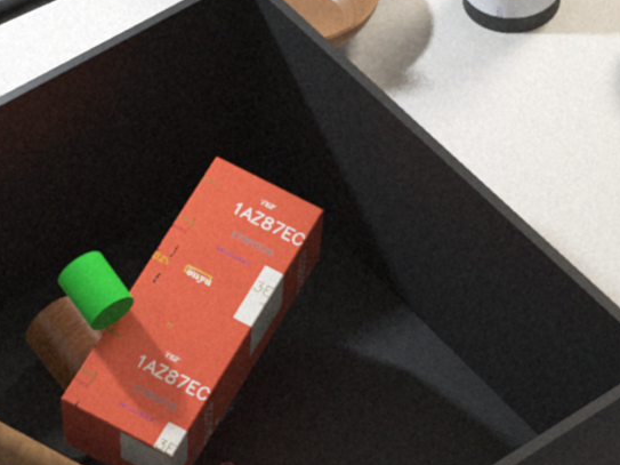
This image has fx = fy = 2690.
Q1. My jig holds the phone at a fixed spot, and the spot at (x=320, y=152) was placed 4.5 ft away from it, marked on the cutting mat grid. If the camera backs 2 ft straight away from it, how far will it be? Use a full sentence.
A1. It works out to 6.5 ft.

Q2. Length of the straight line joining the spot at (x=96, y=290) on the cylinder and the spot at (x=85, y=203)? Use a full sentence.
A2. A string stretched from the spot at (x=96, y=290) on the cylinder to the spot at (x=85, y=203) would measure 0.5 ft.

